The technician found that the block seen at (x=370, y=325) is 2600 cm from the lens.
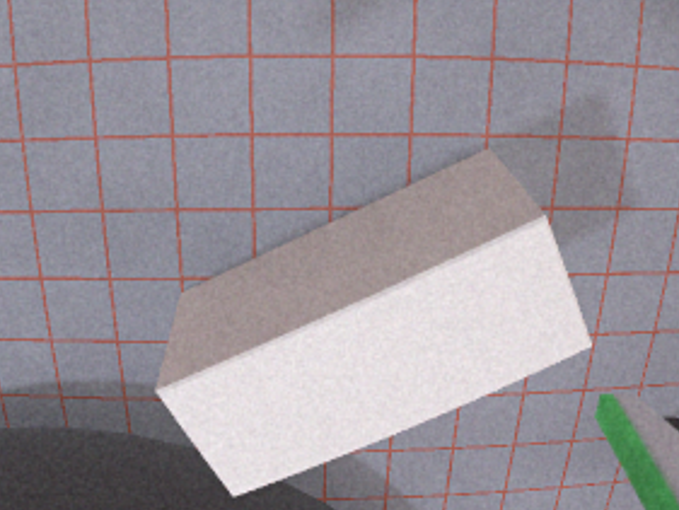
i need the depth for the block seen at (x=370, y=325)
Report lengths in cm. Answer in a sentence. Roughly 16.8 cm. The 2600 cm figure must have the wrong number or unit.
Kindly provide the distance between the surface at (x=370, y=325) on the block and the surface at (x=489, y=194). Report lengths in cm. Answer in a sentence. It's about 4.3 cm.
